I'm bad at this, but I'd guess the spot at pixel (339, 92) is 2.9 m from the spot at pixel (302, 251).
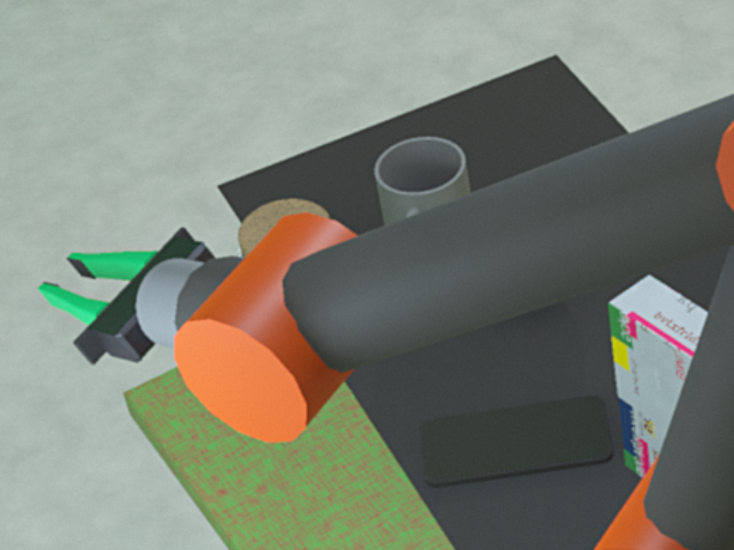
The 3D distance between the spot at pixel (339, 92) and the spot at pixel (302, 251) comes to 2.05 m.
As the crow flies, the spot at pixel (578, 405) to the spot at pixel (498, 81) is 0.443 m.
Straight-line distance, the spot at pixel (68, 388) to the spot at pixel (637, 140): 1.899 m.
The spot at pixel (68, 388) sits 2.966 m from the camera.
